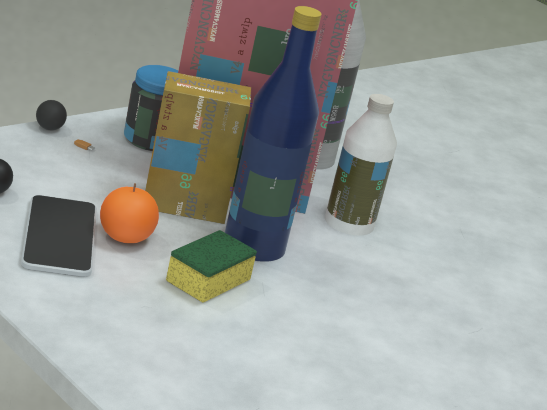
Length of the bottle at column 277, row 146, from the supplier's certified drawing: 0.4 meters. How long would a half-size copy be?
Going by the figure you gave, it's 0.2 meters.
